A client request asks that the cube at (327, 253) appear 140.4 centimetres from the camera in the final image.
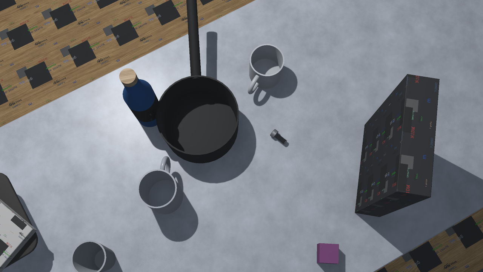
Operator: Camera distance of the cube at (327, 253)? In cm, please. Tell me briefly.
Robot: About 101.5 centimetres from the camera.
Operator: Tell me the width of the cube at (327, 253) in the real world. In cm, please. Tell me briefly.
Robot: Close to 4.3 centimetres.
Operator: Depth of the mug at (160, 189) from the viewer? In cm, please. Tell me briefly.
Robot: Around 108.3 centimetres.
